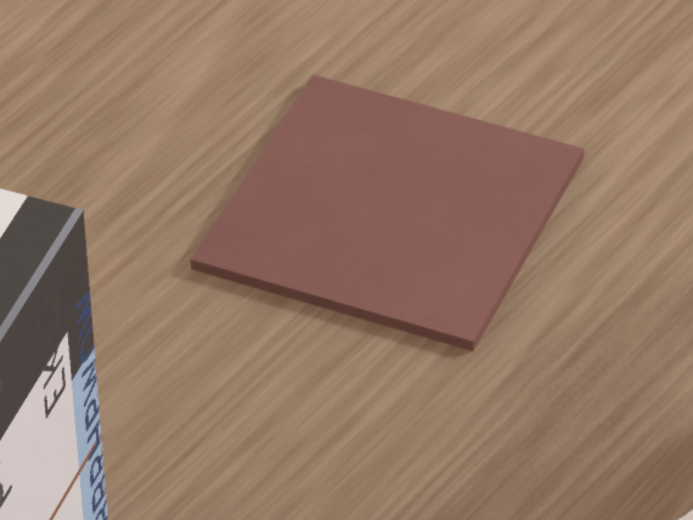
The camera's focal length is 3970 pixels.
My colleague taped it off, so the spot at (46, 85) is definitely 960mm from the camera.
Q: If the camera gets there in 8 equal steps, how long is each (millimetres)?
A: That comes to 120mm.
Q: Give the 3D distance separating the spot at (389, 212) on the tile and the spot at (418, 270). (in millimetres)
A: I get 21mm.
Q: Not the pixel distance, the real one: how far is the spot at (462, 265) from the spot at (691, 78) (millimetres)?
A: I get 89mm.
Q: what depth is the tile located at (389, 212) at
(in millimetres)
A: Depth: 921mm.
